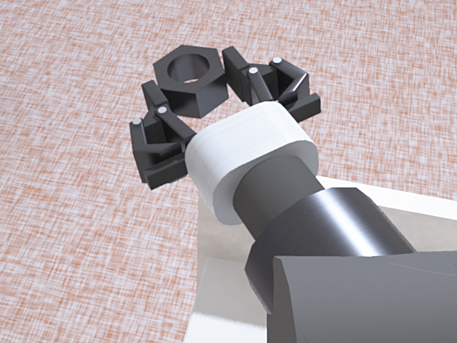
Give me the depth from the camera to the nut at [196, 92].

The nut at [196, 92] sits about 416 millimetres away.

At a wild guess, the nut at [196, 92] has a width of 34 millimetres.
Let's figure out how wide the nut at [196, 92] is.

Around 37 millimetres across.

